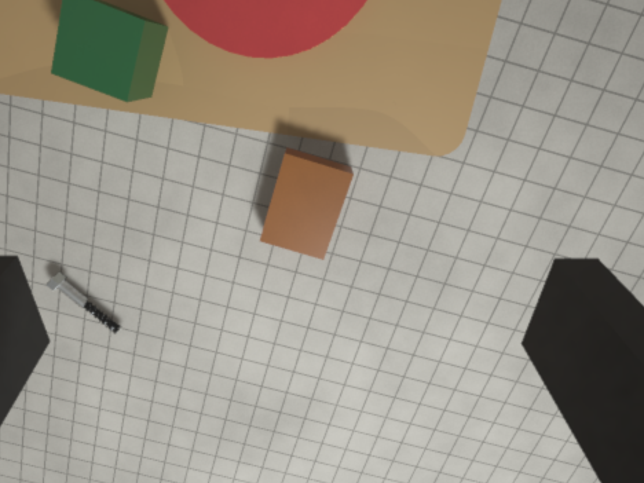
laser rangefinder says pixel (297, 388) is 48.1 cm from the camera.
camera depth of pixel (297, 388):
48.1 cm
